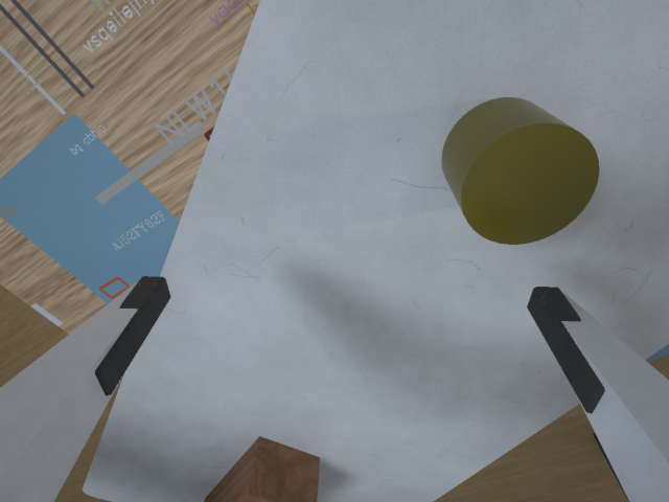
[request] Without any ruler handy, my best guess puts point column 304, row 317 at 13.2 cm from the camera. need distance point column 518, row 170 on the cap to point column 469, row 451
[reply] Straight line: 21 cm.
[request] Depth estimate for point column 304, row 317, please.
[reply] Its depth is about 19.4 cm.
